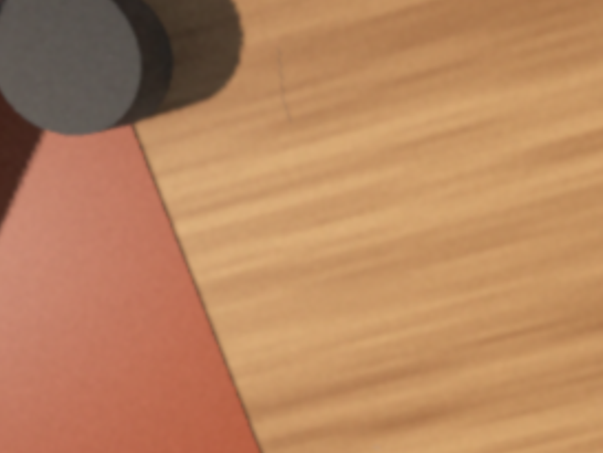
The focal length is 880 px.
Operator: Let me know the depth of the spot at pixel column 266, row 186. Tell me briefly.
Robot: Roughly 8.1 inches.
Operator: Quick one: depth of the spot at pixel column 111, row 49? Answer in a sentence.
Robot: It's 7.4 inches away.
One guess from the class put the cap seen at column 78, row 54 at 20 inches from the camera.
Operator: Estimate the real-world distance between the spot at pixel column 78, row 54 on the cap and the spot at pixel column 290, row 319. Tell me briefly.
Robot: roughly 2.8 inches
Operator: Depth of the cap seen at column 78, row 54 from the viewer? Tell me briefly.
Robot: Roughly 7.5 inches.
